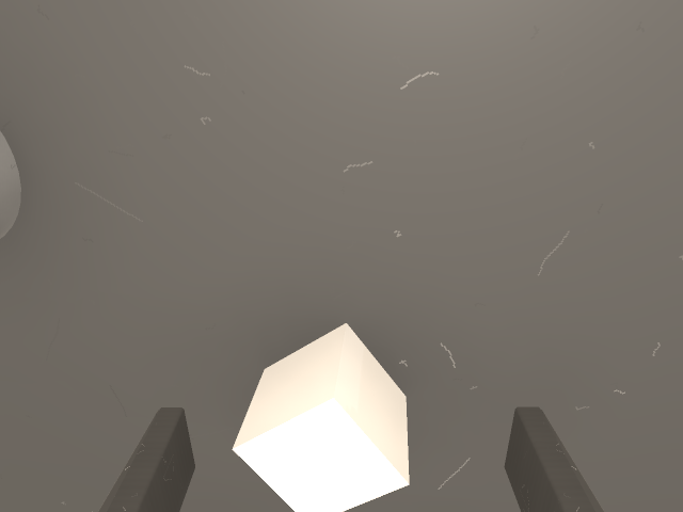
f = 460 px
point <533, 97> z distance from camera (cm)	12
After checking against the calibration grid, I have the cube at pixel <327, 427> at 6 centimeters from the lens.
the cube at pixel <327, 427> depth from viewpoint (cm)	6
